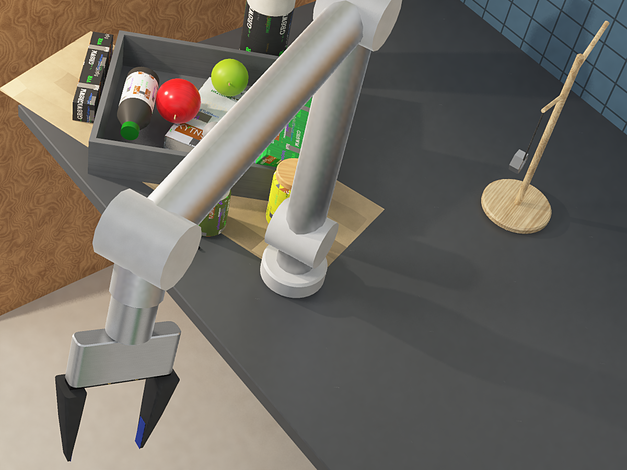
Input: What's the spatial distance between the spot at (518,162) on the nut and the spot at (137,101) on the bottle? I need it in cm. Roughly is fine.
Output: 64 cm
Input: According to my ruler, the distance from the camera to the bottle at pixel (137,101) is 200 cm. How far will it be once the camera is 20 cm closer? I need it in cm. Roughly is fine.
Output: 180 cm
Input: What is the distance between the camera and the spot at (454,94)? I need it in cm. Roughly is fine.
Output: 234 cm
